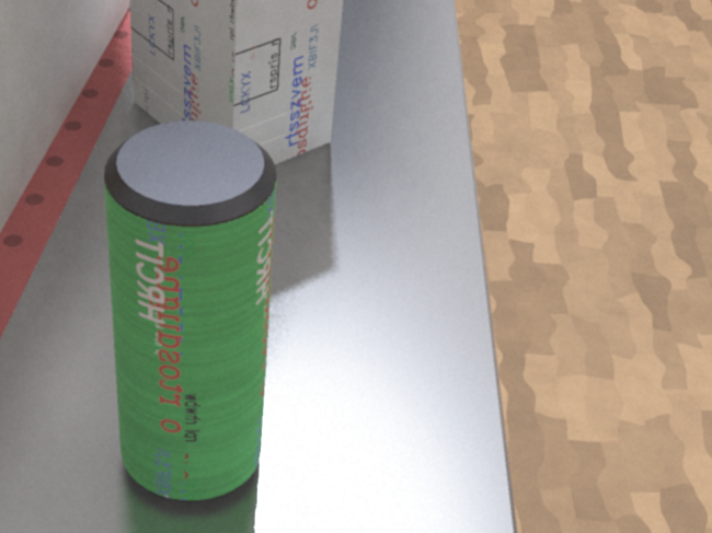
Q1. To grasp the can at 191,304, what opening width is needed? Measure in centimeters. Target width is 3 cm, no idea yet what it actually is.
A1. 5

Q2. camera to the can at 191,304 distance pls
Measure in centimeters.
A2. 38

